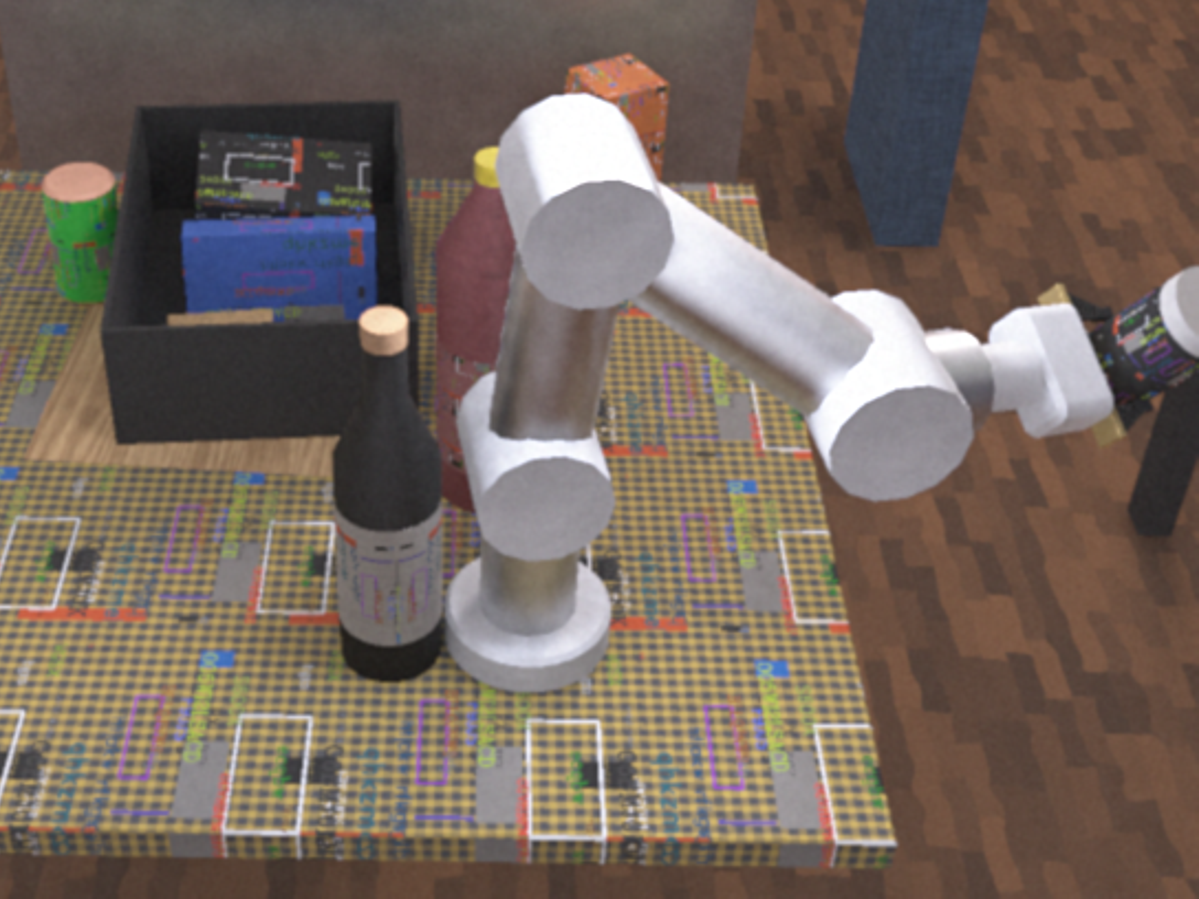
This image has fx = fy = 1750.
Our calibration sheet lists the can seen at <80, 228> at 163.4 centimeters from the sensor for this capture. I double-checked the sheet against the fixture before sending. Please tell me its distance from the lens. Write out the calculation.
Distance ≈ 163.4 cm (from the question)
There's nothing to calculate: the depth is 163.4 cm.
